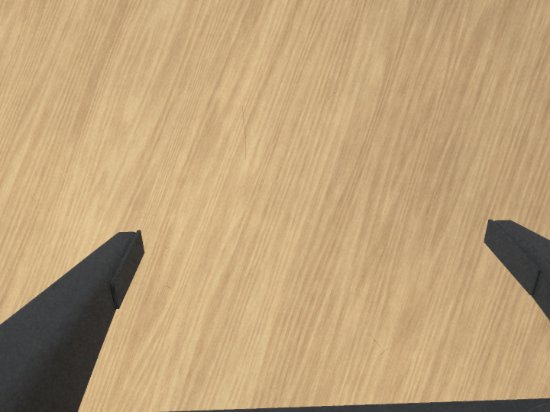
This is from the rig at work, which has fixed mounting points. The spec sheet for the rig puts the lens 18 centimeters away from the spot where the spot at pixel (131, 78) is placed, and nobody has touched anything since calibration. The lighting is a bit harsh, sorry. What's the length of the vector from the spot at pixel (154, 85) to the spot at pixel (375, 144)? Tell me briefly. I get 8.9 centimeters.
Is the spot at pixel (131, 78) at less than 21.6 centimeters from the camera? yes
